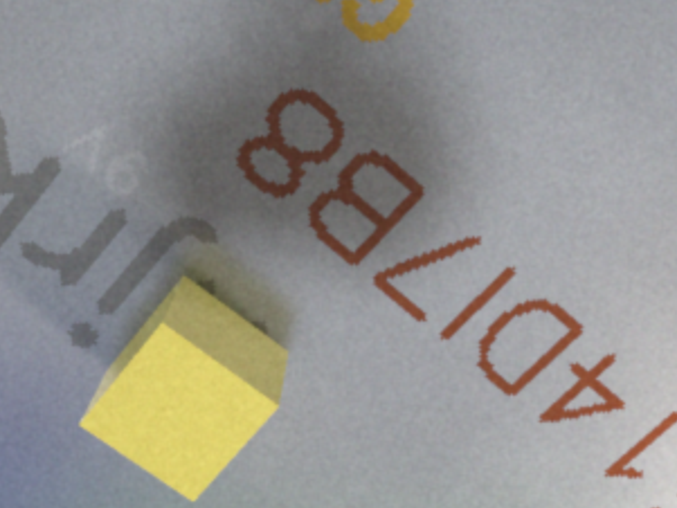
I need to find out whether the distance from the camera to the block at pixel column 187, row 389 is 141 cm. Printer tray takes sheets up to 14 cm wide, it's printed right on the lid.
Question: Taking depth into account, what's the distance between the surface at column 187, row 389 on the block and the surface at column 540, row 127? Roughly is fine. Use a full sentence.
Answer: Going straight from the surface at column 187, row 389 on the block to the surface at column 540, row 127 covers 7 cm.

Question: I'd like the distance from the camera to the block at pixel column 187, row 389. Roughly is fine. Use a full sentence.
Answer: The depth of the block at pixel column 187, row 389 is 17 cm.

